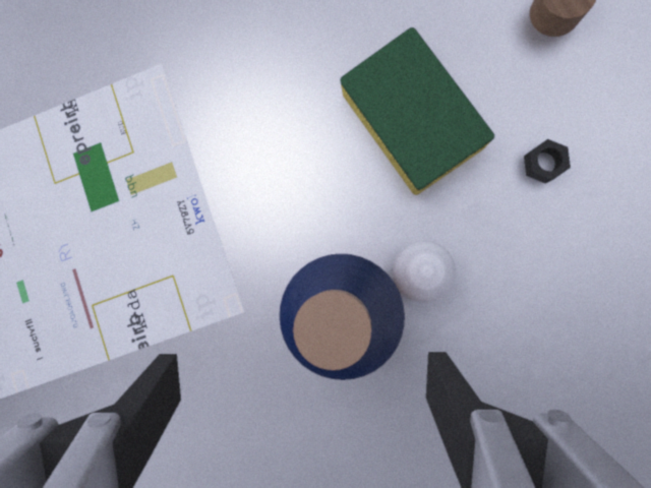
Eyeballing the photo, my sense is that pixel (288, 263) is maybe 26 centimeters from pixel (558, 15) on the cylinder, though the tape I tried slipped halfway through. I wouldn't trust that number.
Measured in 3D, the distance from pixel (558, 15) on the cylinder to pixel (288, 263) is 25.6 centimeters.
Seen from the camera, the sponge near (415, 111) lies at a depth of 30.9 centimeters.
